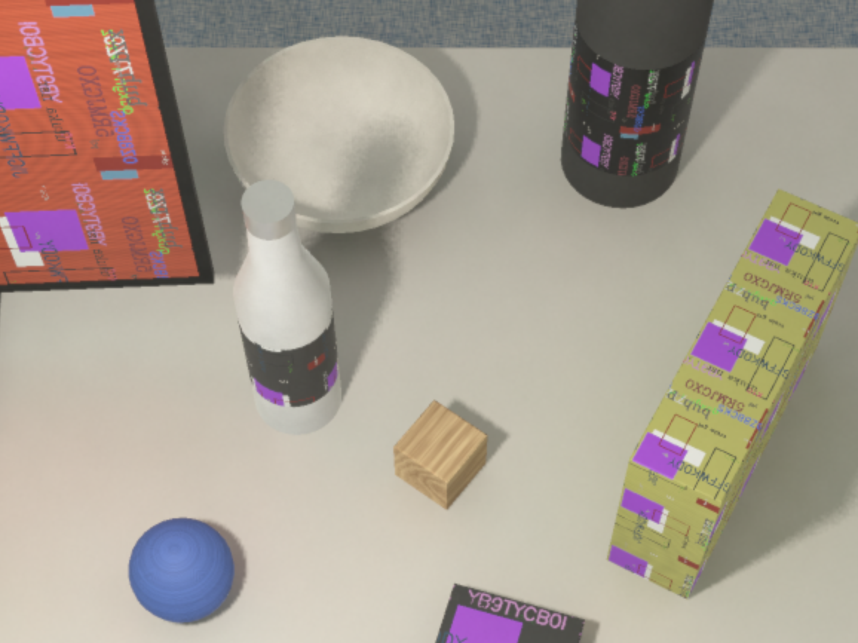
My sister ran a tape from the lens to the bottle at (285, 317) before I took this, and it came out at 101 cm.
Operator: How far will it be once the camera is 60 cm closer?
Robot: That would be 41 cm.
